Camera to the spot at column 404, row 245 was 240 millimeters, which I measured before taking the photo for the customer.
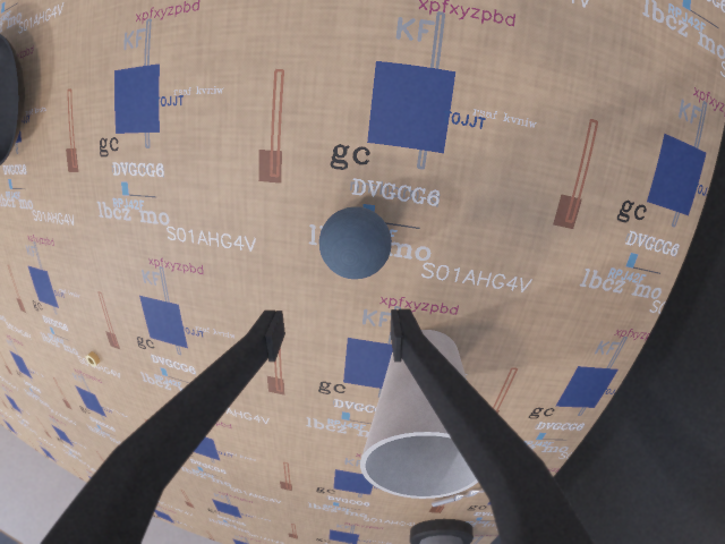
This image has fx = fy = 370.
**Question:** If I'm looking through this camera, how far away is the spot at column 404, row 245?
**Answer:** It's 240 millimeters away.

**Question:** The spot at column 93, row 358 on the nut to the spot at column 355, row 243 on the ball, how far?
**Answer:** Straight line: 368 millimeters.

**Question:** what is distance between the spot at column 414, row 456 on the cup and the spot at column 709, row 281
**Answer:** I get 604 millimeters.

